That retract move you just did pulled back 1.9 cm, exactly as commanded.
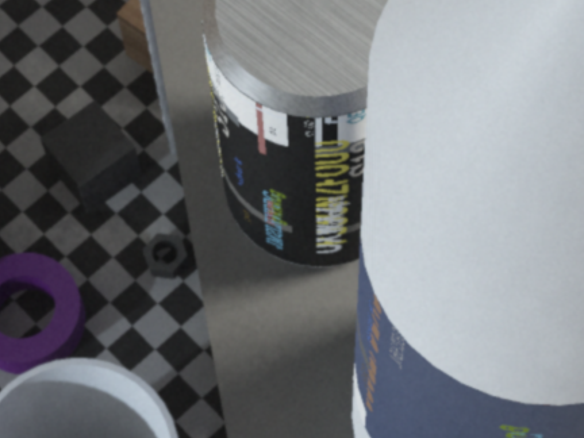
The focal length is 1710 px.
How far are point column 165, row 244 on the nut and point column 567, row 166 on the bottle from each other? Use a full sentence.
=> A straight line from point column 165, row 244 on the nut to point column 567, row 166 on the bottle would be 53.8 cm long.
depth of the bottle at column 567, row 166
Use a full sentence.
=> The bottle at column 567, row 166 sits 31.1 cm from the camera.
